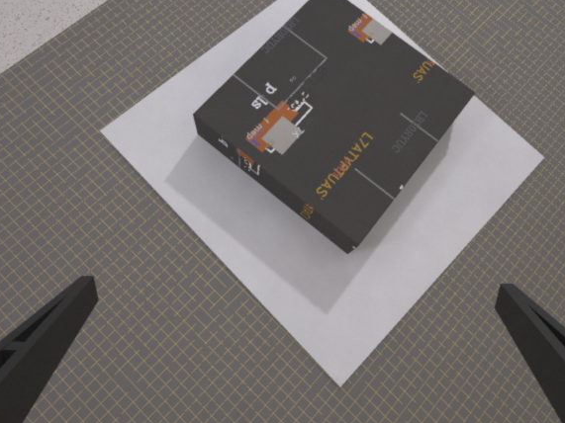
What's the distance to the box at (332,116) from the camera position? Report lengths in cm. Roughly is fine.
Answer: 37
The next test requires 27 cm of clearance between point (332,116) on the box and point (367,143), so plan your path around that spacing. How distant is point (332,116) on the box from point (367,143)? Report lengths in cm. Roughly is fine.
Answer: 4
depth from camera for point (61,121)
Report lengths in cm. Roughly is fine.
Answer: 39
